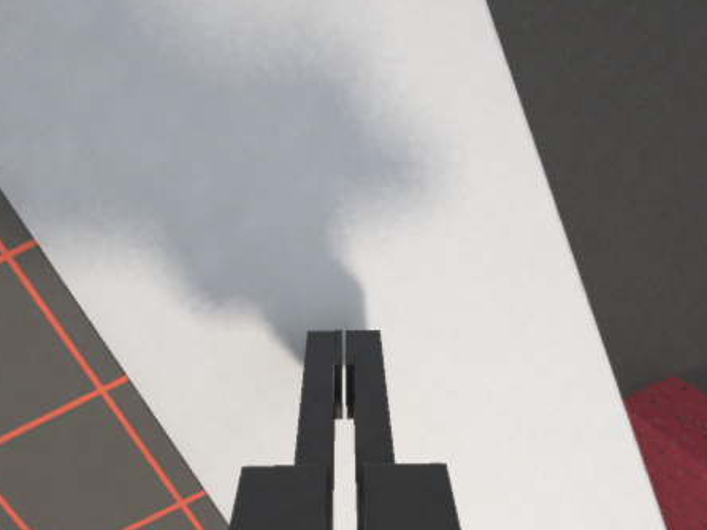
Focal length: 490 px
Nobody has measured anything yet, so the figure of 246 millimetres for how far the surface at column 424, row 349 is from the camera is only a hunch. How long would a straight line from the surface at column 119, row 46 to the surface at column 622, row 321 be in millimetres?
1229 millimetres
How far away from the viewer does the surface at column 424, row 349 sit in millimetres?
178 millimetres
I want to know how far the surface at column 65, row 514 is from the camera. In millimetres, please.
173 millimetres
